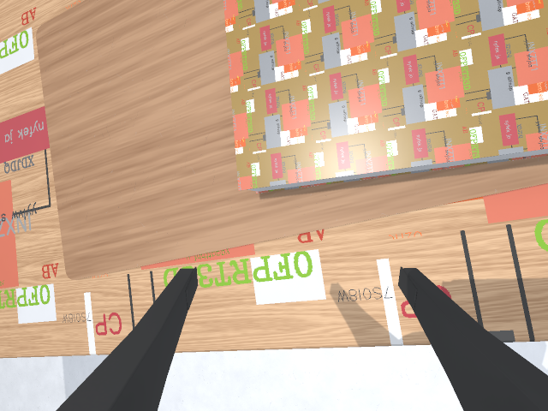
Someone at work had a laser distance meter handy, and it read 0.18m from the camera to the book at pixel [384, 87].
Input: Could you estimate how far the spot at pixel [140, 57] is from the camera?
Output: 0.27m from the camera.
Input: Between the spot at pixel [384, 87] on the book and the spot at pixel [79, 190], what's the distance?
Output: 0.243m
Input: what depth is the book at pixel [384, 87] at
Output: The depth is 0.18m.
